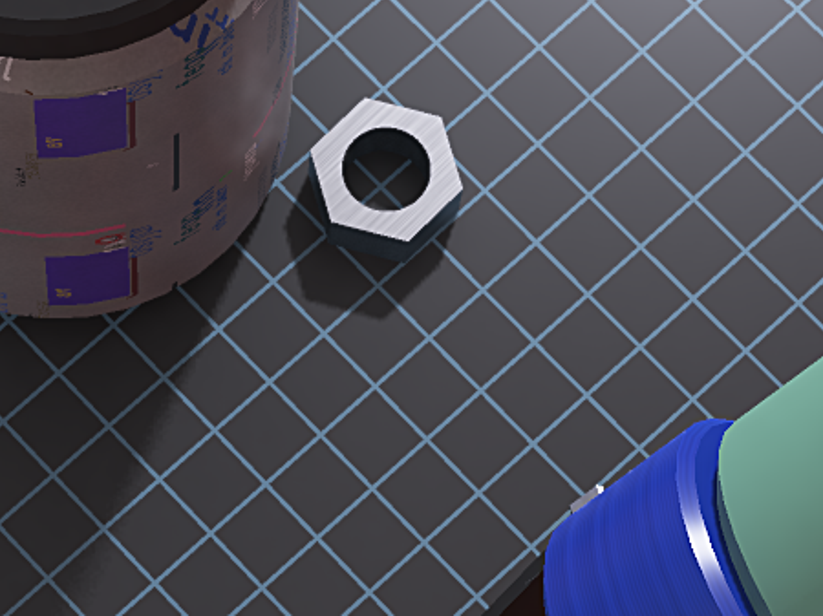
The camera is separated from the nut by 89.1 centimeters.
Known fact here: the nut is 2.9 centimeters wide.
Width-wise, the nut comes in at 2.9 centimeters.
